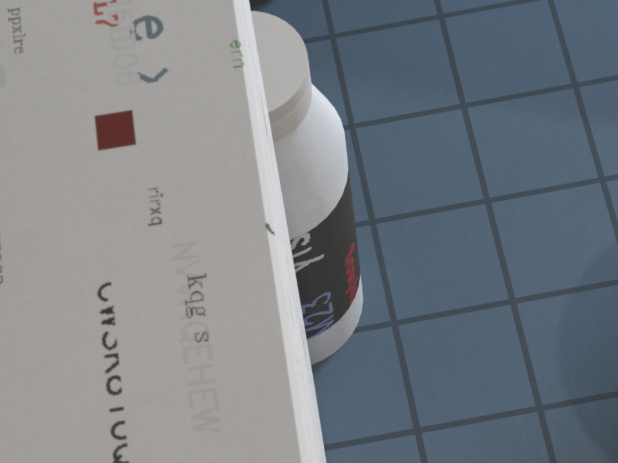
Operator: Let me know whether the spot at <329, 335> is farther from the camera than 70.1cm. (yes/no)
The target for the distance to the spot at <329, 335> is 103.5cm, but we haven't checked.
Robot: No.
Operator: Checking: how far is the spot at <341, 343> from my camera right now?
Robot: 55.2cm.
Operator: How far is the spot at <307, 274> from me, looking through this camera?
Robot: 51cm.
